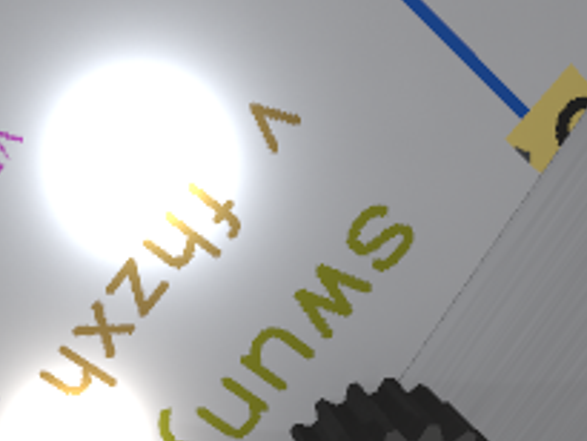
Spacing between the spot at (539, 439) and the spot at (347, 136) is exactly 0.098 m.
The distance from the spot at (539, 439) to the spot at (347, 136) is 0.098 m.
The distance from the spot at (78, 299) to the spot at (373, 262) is 0.069 m.
